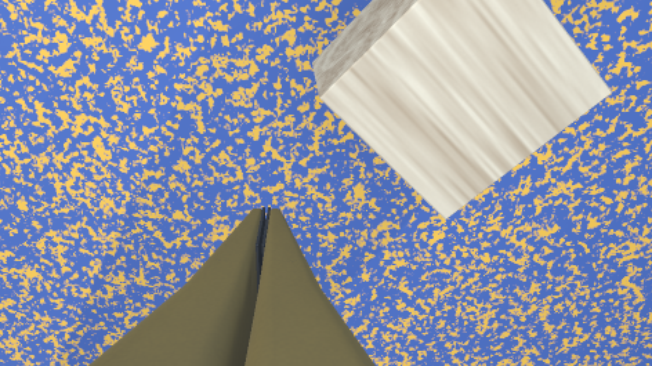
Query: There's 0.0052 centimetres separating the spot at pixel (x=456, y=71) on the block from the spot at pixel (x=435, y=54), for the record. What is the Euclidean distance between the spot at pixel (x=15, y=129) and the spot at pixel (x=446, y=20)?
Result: 16.7 centimetres
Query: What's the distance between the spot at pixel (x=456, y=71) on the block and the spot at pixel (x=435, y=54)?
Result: I think there's been a mix-up: it looks like 0.7 centimetres, not 0.0052 centimetres.
